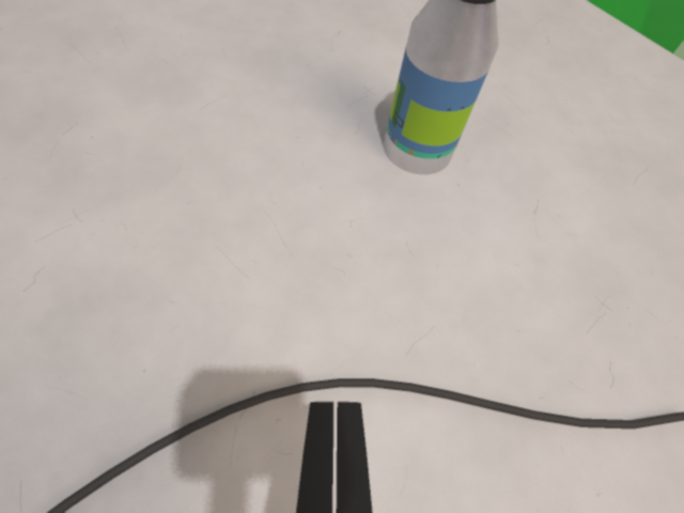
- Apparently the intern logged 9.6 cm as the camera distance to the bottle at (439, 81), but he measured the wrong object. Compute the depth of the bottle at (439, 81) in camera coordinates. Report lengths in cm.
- 24.8 cm
